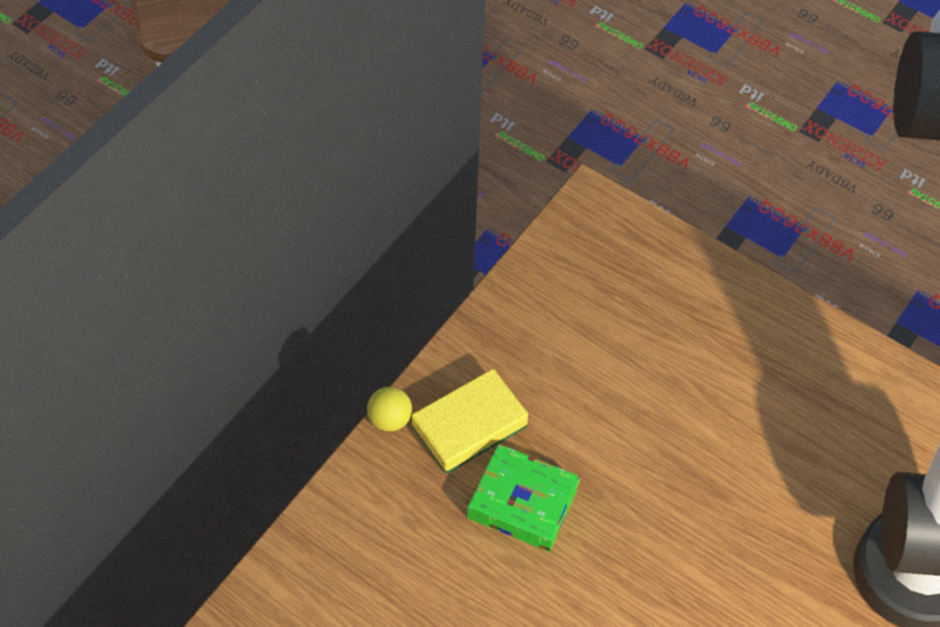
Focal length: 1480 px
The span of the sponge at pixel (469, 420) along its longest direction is 0.1 m.
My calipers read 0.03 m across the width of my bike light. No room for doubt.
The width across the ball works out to 0.04 m.
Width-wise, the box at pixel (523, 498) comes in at 0.08 m.
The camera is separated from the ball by 1.4 m.
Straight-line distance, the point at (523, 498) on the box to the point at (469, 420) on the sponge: 0.1 m.
